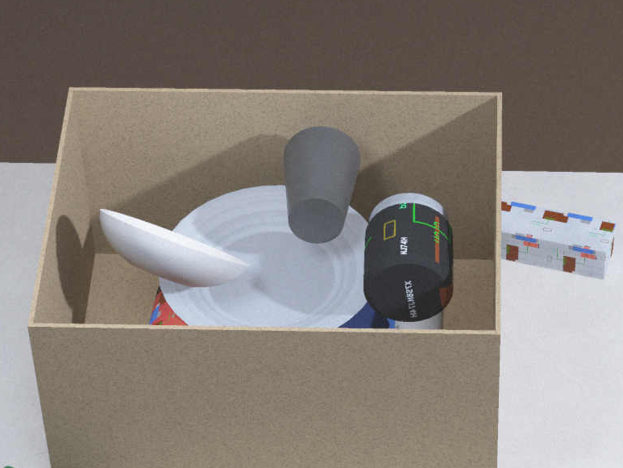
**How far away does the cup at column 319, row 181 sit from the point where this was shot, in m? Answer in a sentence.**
It's roughly 2.36 m from the lens.

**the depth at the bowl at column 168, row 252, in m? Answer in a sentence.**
It's about 2.28 m away.

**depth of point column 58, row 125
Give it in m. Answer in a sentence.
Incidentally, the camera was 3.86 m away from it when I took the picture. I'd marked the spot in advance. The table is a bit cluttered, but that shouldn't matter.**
I'll go with the given 3.86 m.

